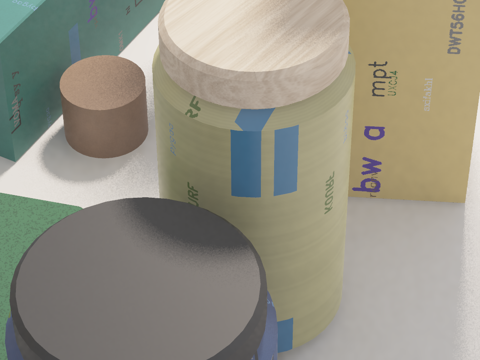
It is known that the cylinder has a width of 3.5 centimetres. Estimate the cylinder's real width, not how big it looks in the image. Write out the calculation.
Actual size = 3.5 cm (your figure)
So the width is 3.5 cm.
